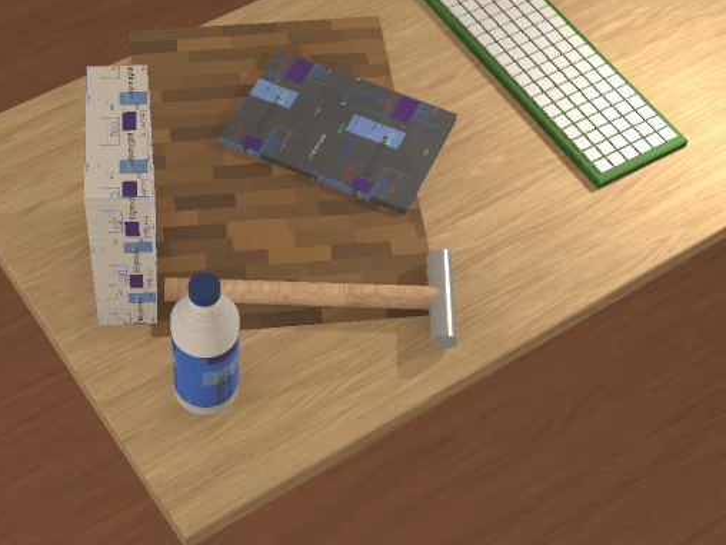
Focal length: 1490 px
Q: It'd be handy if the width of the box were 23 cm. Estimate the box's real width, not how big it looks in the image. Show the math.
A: Distance ≈ 139.1 cm
Edges: (84, 195), (153, 194)
Size in the image = √((153 − 84)² + (195 − 194)²) = 69 px
True size = distance × size in the image ÷ focal length = 139.1 × 69 ÷ 1490 = 6.4 cm
